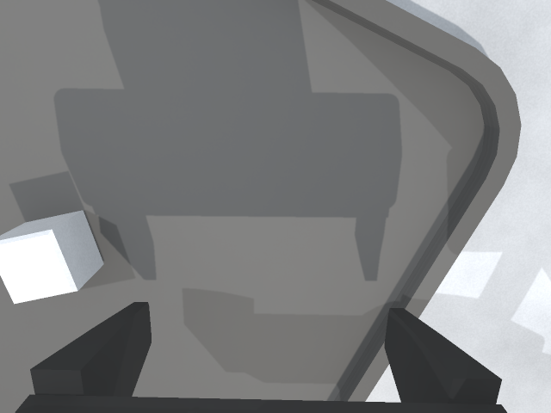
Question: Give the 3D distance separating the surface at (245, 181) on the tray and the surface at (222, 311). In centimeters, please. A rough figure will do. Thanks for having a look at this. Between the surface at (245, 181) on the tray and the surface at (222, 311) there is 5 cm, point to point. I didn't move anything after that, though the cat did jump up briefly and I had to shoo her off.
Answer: 5 cm

